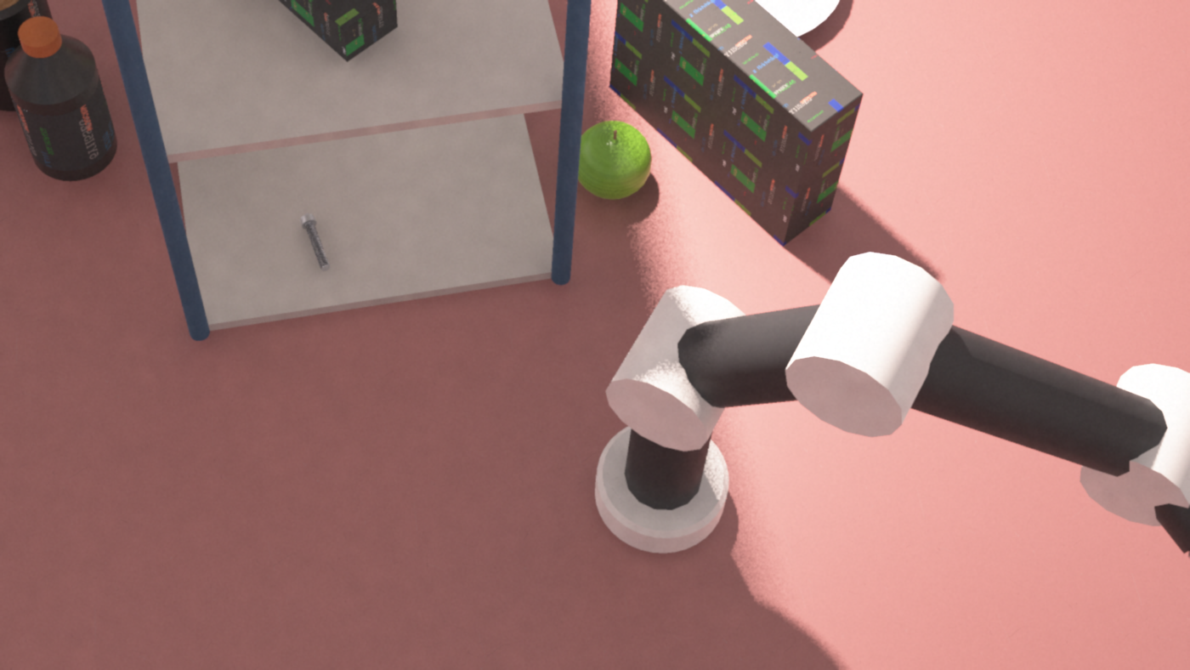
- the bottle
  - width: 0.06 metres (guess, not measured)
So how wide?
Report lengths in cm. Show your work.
Distance ≈ 148.7 cm
Edge pixels: (17, 112), (101, 84)
Size in the image = √((101 − 17)² + (112 − 84)²) = 89 px
Focal length ≈ 1890 px
Real size = distance × size in the image / focal length = 148.7 × 89 / 1890 = 7.0 cm
